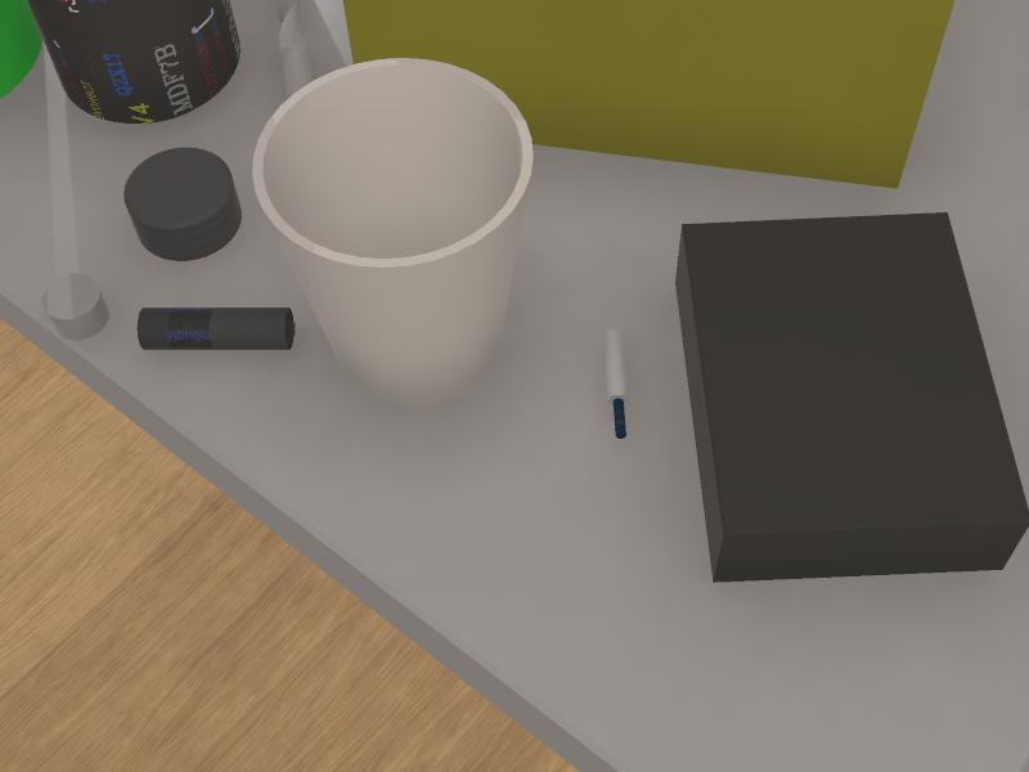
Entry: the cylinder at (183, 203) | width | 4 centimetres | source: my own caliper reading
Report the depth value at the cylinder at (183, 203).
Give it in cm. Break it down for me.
Physical size ~ 4.0 cm (given)
Endpoints: (132, 221), (235, 187)
Size in the image = sqrt((235 - 132)**2 + (221 - 187)**2) = 108 px
Focal length ~ 1390 px
Distance from the camera = focal length * physical size / size in the image = 1390 * 4.0 / 108 = 51.5 cm
